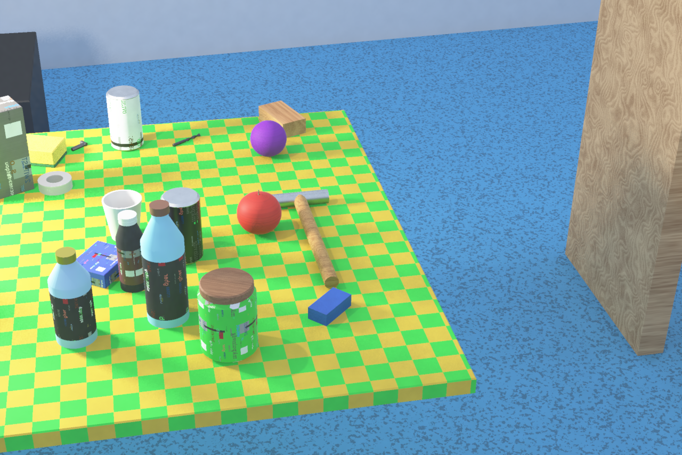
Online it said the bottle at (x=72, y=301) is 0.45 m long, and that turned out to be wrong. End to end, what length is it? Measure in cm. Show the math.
Depth ≈ 164.7 cm
Edges: (64, 246), (78, 348)
Apparent span = √((78 − 64)² + (348 − 246)²) = 103 px
Focal length ≈ 1090 px
Real span = depth × apparent span / focal length = 164.7 × 103 / 1090 = 15.6 cm
